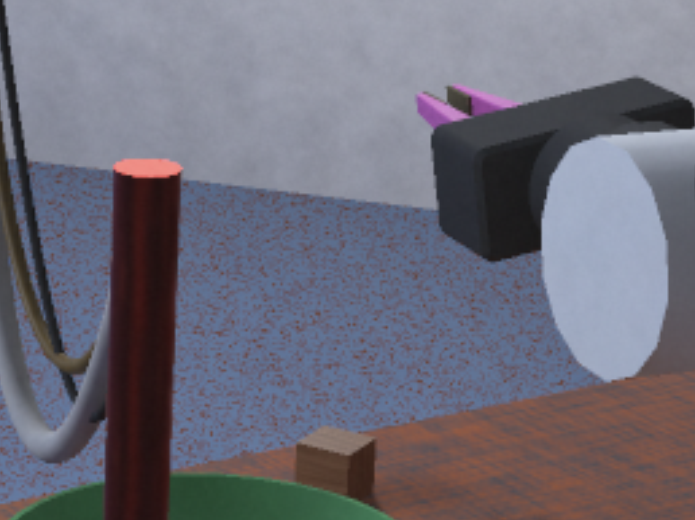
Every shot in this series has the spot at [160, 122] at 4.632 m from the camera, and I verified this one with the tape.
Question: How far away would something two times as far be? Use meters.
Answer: 9.264 m

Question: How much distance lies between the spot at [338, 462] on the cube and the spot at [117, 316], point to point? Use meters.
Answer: 0.622 m

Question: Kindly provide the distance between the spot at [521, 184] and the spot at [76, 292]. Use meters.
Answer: 2.747 m

